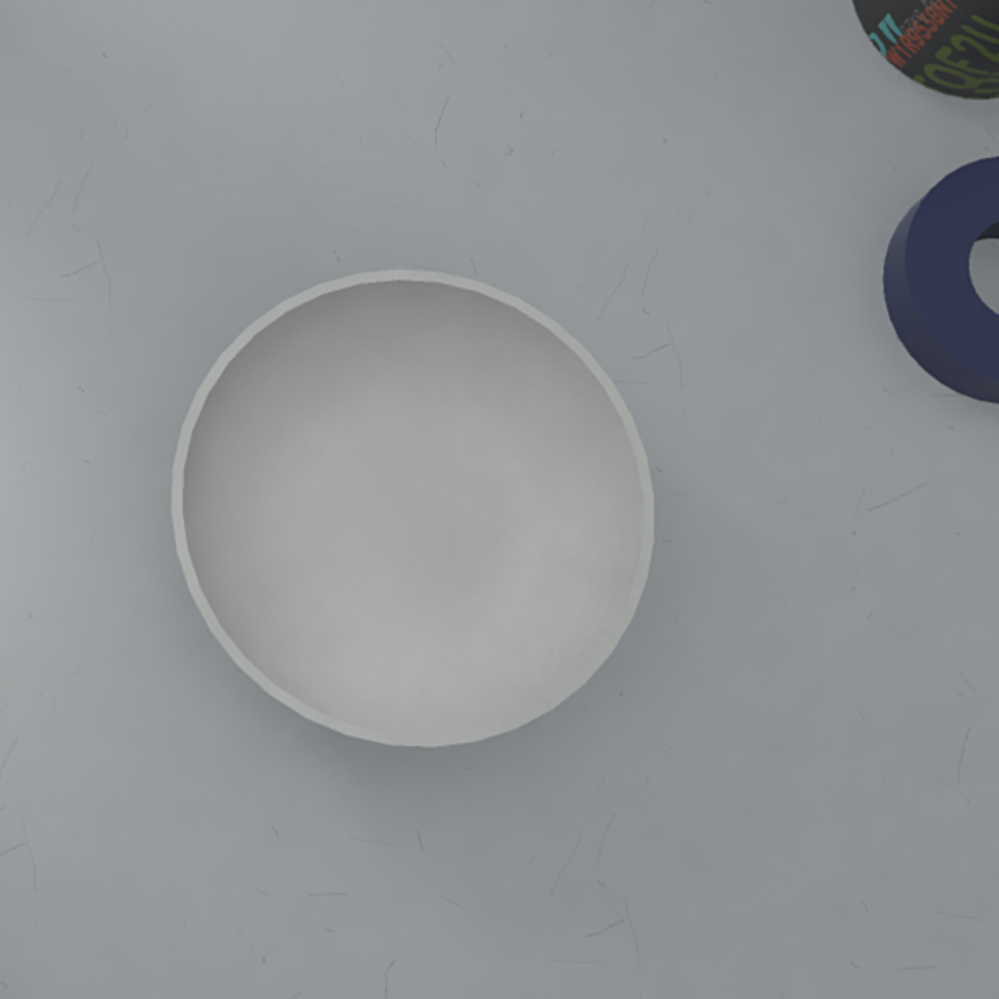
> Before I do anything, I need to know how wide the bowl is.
133 millimetres
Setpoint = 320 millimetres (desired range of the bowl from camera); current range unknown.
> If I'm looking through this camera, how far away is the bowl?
806 millimetres
